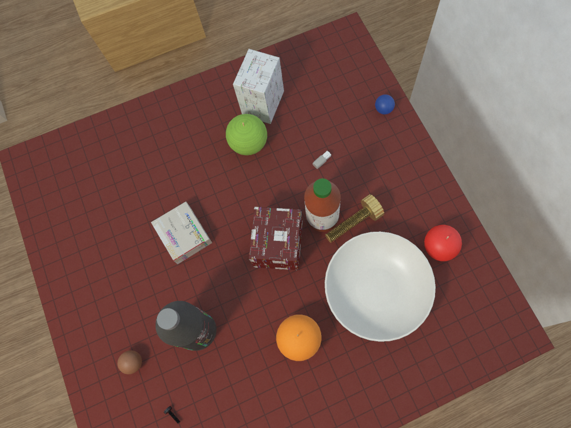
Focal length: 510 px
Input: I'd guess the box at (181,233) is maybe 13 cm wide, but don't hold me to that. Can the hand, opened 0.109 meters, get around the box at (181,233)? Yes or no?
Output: yes
